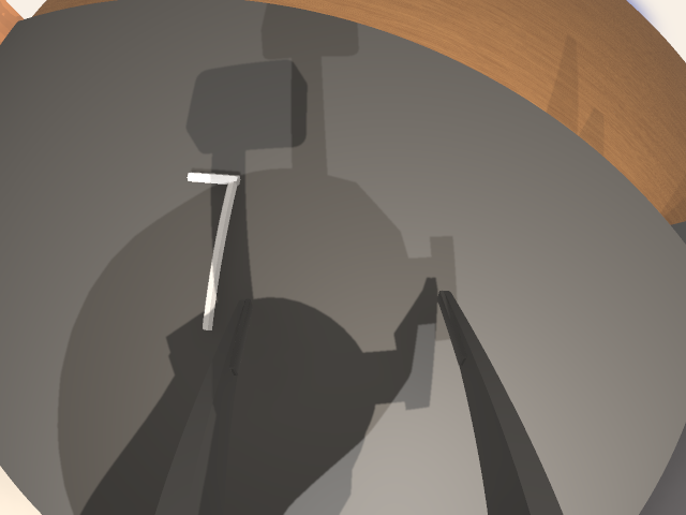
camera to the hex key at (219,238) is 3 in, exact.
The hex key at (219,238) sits 3 in from the camera.
